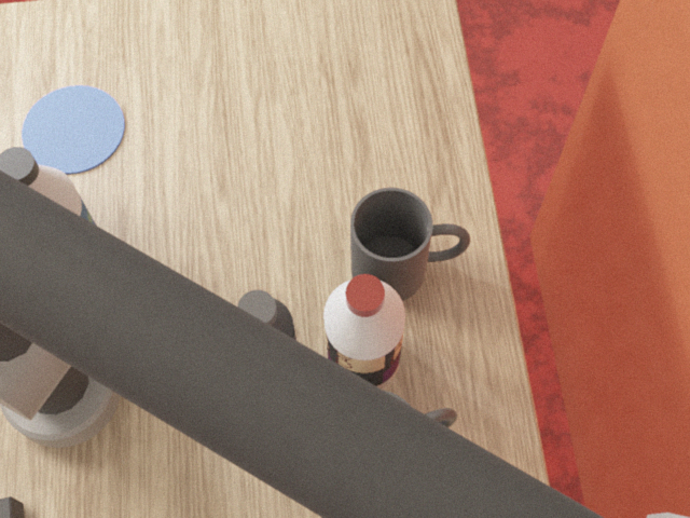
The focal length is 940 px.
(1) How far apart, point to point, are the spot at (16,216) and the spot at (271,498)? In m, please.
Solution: roughly 0.466 m
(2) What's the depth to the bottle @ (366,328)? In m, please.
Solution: roughly 0.727 m
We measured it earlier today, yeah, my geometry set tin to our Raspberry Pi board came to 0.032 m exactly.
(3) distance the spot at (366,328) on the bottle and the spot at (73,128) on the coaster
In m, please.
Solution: roughly 0.412 m
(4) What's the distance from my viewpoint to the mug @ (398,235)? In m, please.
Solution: roughly 0.895 m
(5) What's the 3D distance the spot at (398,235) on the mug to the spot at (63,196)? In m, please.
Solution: roughly 0.31 m
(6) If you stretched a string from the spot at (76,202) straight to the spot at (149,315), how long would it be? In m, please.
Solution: roughly 0.42 m
